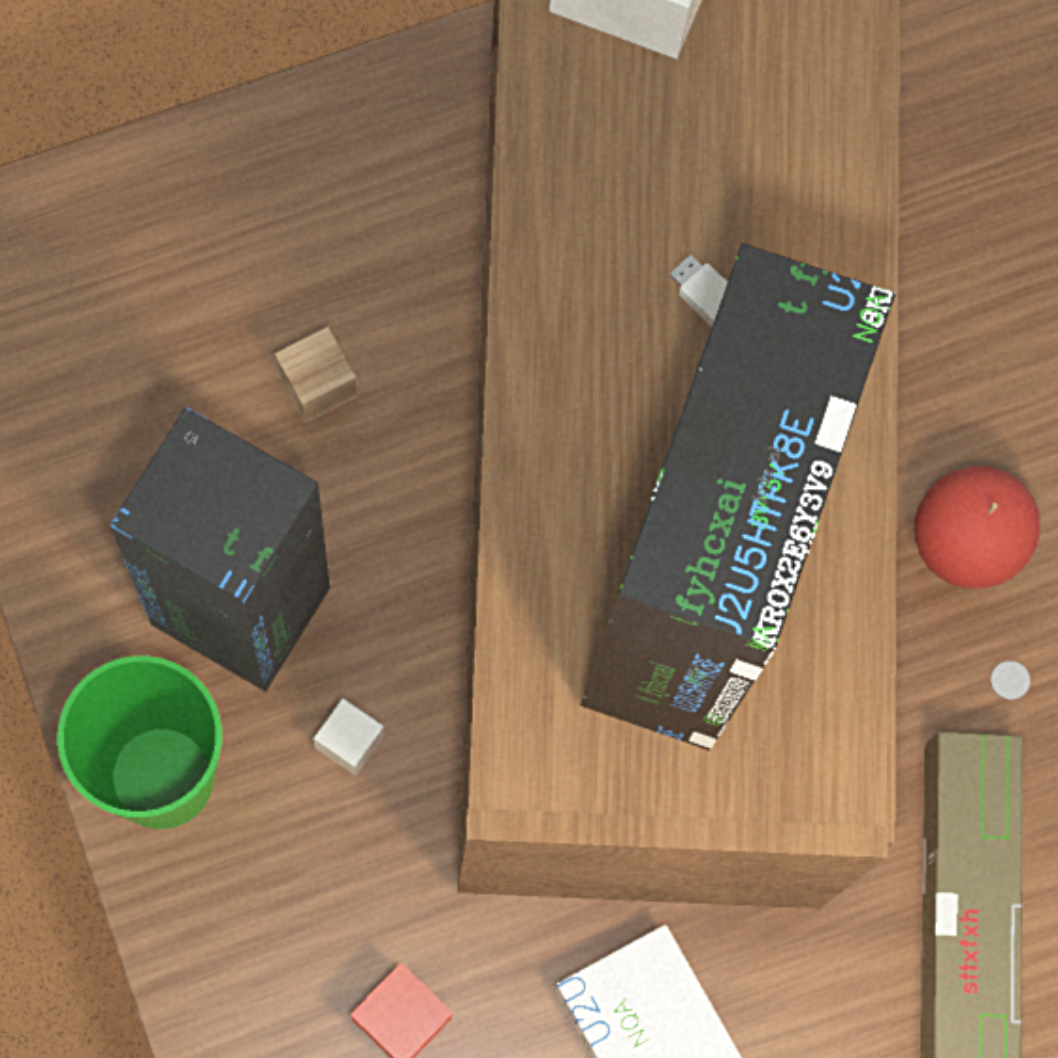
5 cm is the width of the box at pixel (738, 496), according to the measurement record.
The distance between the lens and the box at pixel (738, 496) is 74 cm.
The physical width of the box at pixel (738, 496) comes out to 5 cm.
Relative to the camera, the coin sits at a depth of 104 cm.
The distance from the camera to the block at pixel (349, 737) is 102 cm.
